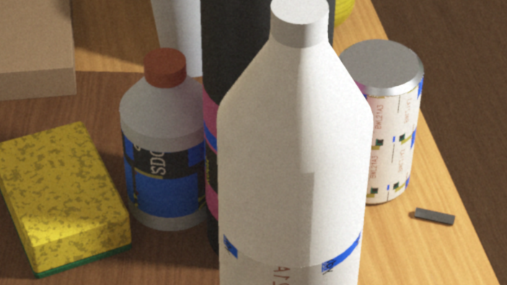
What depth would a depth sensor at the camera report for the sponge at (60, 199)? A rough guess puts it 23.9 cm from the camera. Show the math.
Real size ≈ 7.7 cm
Edges: (11, 217), (110, 177)
Size in pixels = √((110 − 11)² + (217 − 177)²) = 107 px
Focal length ≈ 1170 px
Distance from the camera = focal length × real size ÷ size in pixels = 1170 × 7.7 ÷ 107 = 84.2 cm
